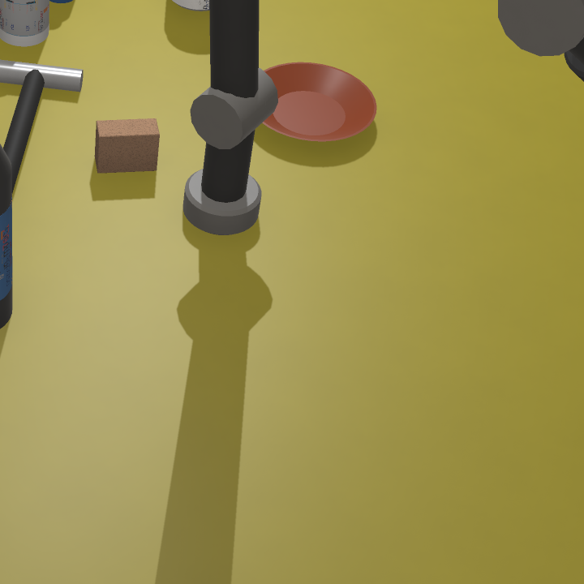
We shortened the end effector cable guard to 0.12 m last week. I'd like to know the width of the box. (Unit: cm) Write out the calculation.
Depth ≈ 158.3 cm
Edge pixels: (95, 147), (158, 144)
Size in pixels = √((158 − 95)² + (147 − 144)²) = 63 px
Focal length ≈ 1430 px
Physical size = depth × size in pixels / focal length = 158.3 × 63 / 1430 = 7.0 cm
